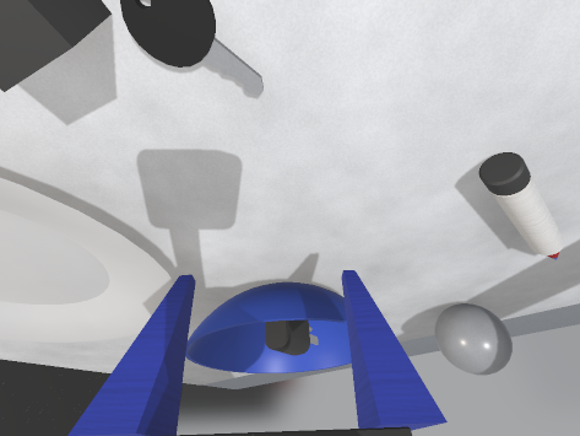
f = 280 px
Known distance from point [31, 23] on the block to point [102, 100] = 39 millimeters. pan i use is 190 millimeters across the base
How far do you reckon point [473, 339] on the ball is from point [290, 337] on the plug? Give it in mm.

Measured in 3D, the distance from point [473, 339] on the ball to point [290, 337] on the plug is 147 millimeters.

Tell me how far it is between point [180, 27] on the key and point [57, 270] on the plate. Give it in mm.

Straight-line distance, point [180, 27] on the key to point [57, 270] on the plate: 171 millimeters.

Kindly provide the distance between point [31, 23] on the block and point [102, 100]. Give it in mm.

The segment joining point [31, 23] on the block and point [102, 100] has a length of 39 millimeters.

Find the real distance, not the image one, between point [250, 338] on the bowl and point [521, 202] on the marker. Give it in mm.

As the crow flies, point [250, 338] on the bowl to point [521, 202] on the marker is 225 millimeters.

